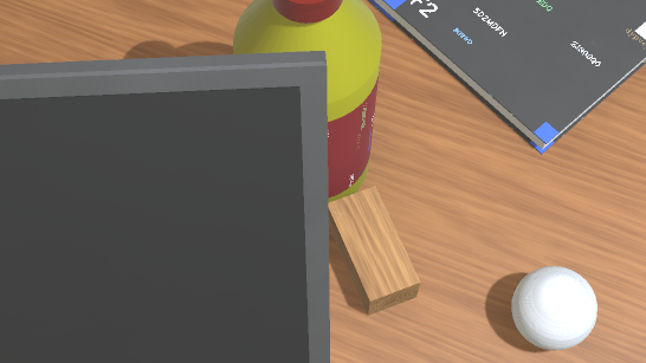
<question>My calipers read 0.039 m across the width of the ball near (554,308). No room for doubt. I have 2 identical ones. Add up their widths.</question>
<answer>0.078 m.</answer>
